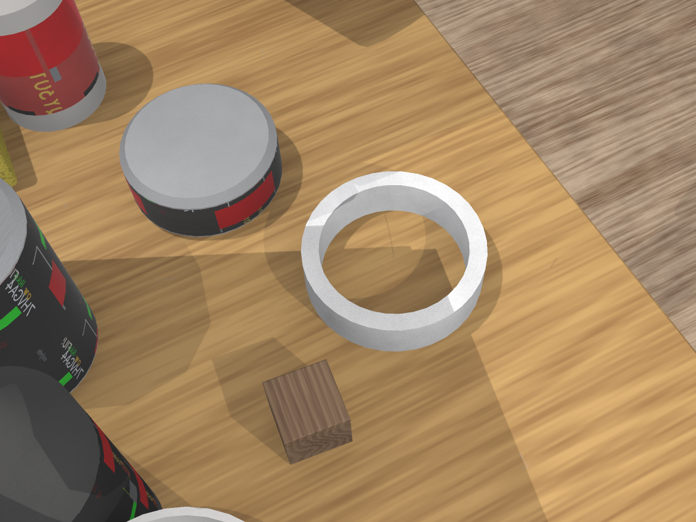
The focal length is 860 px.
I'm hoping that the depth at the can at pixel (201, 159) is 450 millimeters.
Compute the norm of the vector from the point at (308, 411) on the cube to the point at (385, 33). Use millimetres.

266 millimeters

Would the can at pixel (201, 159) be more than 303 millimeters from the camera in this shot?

yes

